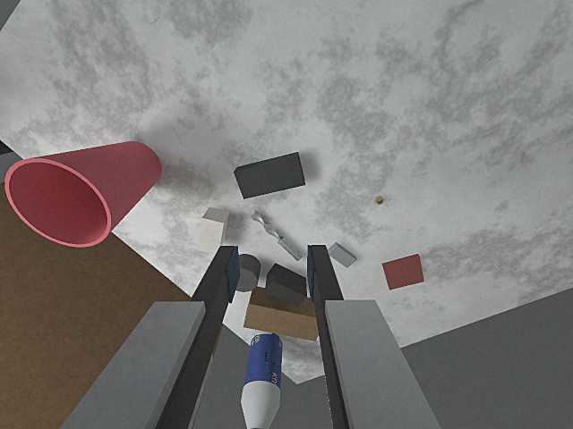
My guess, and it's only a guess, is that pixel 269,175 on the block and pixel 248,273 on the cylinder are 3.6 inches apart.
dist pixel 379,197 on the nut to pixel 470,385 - 106.5 inches
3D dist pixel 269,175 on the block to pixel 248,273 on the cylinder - 5.4 inches
